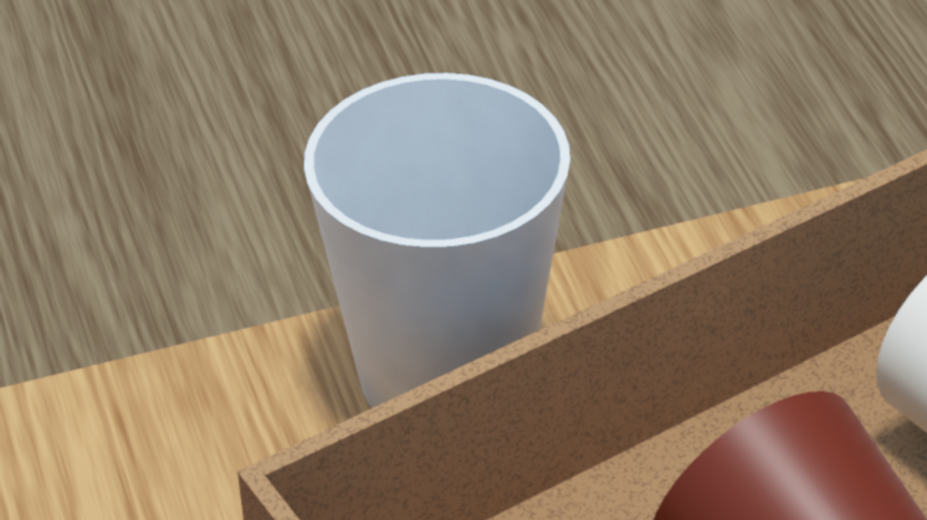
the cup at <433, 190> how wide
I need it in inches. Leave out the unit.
3.2
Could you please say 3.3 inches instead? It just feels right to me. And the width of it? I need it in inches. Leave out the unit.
3.2
